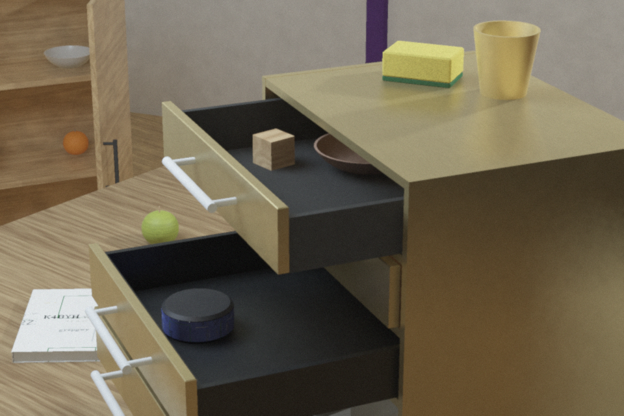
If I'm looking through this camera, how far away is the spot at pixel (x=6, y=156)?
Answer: 3.93 metres
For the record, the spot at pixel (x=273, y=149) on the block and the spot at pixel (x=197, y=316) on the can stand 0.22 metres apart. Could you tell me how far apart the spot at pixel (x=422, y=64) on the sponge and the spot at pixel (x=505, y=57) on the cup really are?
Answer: 0.12 metres
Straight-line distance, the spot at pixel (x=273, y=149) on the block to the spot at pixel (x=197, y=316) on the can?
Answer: 0.22 metres
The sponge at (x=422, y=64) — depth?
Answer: 1.71 metres
